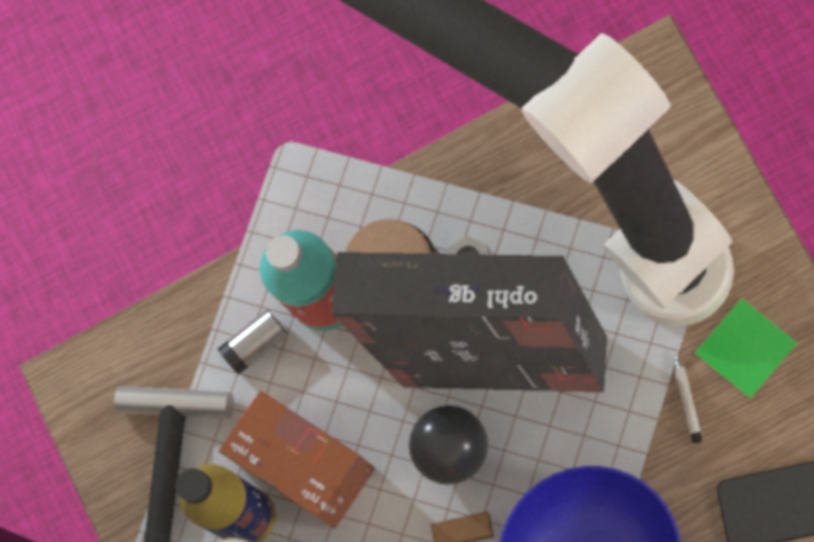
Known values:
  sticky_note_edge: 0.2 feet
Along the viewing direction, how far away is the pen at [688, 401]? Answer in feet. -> about 7.4 feet
